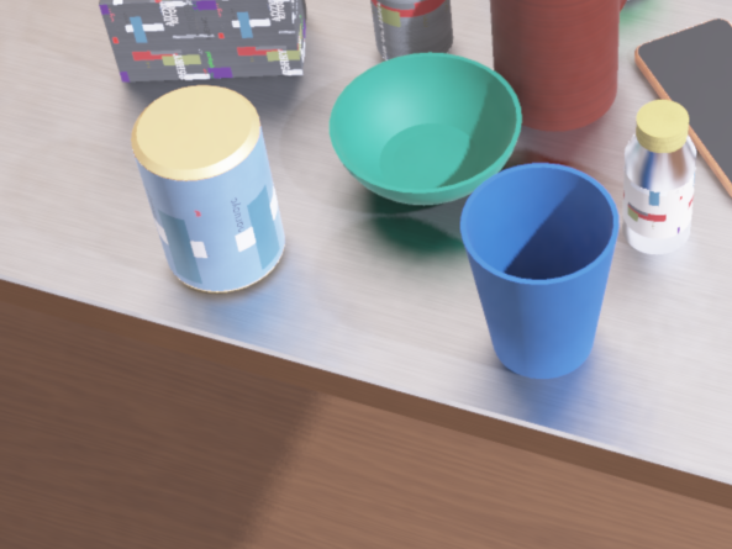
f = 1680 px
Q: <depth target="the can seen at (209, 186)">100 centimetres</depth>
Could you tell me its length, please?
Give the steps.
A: Distance from the camera ≈ 100.0 cm (your figure)
Opposite edges: (182, 89), (239, 287)
Size in the image = √((239 - 182)² + (287 - 89)²) = 206 px
True size = distance from the camera · size in the image / focal length = 100.0 · 206 / 1680 = 12.3 cm
